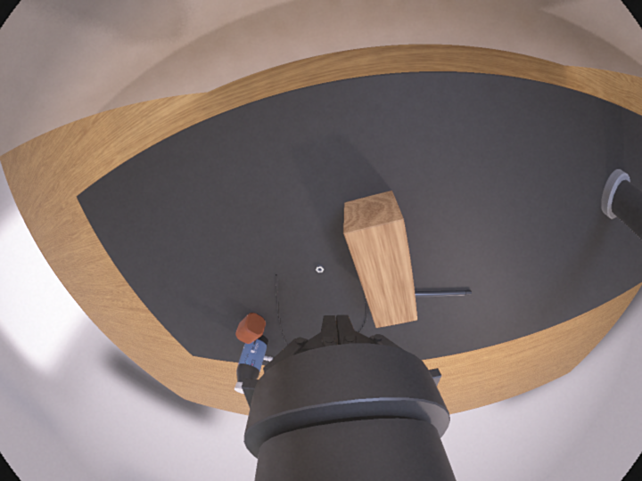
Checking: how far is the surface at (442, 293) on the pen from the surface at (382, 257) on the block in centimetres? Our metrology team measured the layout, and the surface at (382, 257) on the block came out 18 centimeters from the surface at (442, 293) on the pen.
Straight line: 18 centimeters.
